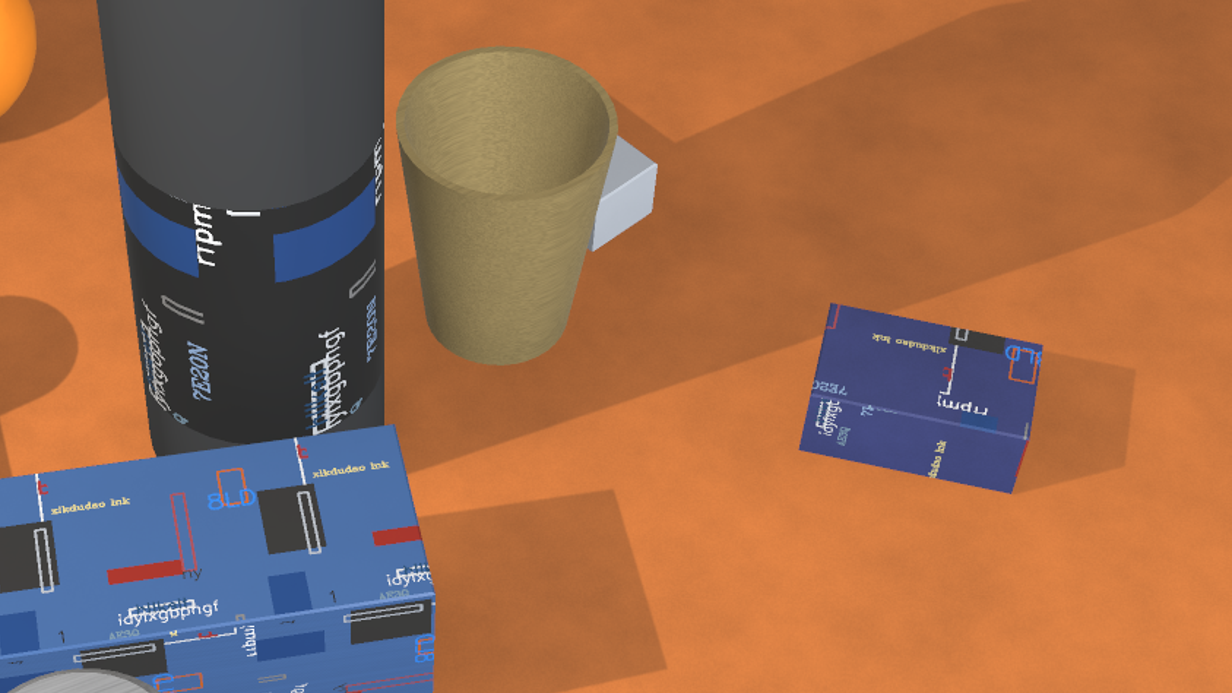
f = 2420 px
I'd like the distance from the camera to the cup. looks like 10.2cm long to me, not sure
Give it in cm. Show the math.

Real span ≈ 11.6 cm
Opposite edges: (446, 348), (527, 49)
Span in pixels = √((527 - 446)² + (348 - 49)²) = 310 px
Distance = focal length · real span / span in pixels = 2420 · 11.6 / 310 = 90.6 cm
